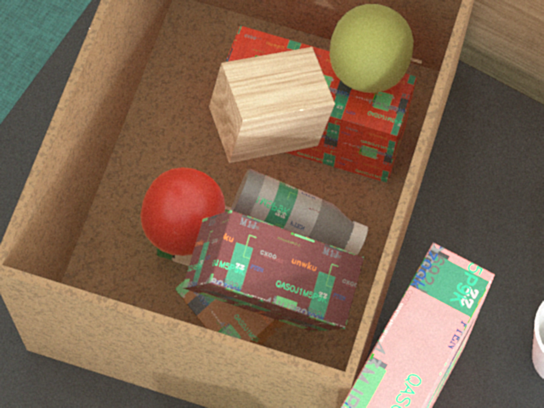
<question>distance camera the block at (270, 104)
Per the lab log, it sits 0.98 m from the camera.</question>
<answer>0.98 m.</answer>
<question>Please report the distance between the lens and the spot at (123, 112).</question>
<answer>1.11 m.</answer>
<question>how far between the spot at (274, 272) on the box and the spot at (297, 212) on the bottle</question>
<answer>0.09 m.</answer>
